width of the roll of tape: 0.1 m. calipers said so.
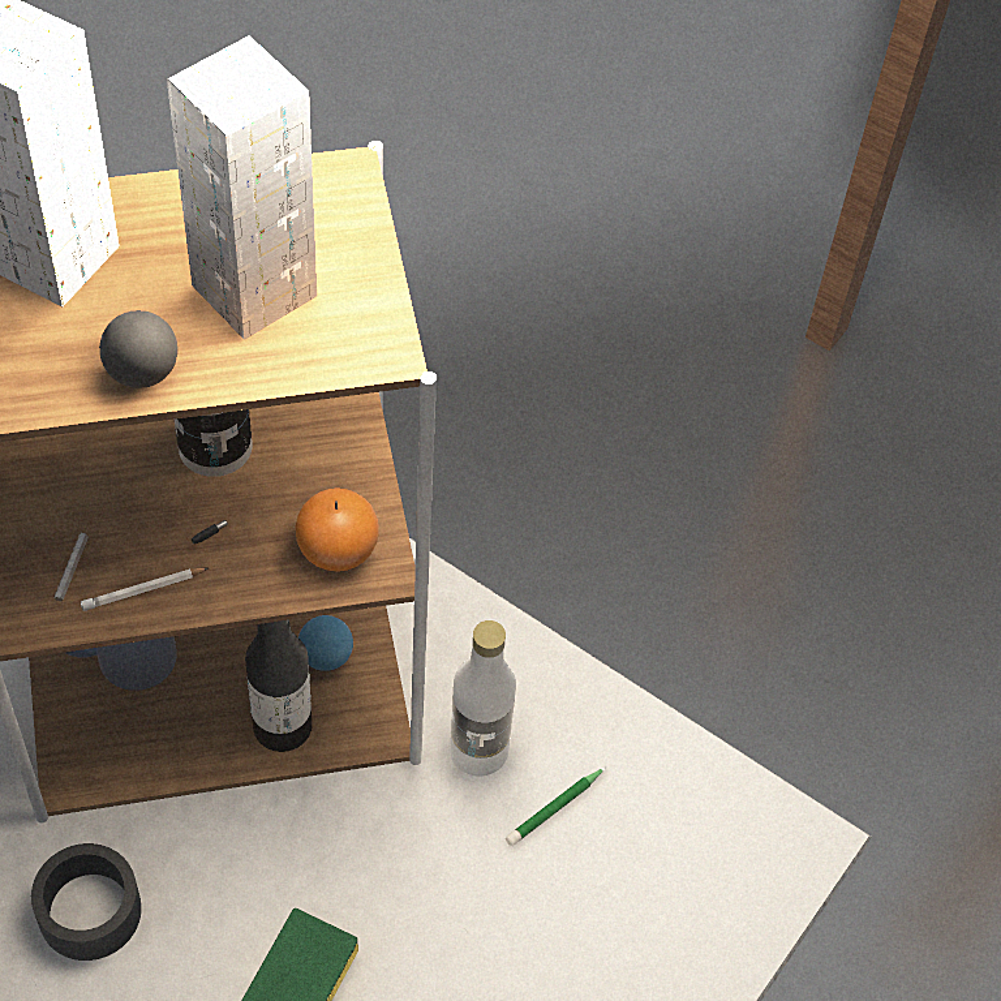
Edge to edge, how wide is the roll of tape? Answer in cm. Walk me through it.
True size = 10.0 cm (your figure)
There's nothing to calculate: the width is 10.0 cm.
